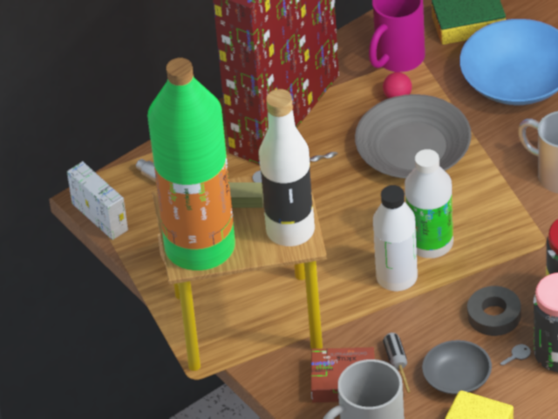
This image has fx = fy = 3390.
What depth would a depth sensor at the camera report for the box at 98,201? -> roughly 14.6 ft
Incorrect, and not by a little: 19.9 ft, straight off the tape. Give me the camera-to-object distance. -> 19.9 ft
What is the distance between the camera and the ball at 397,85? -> roughly 20.5 ft
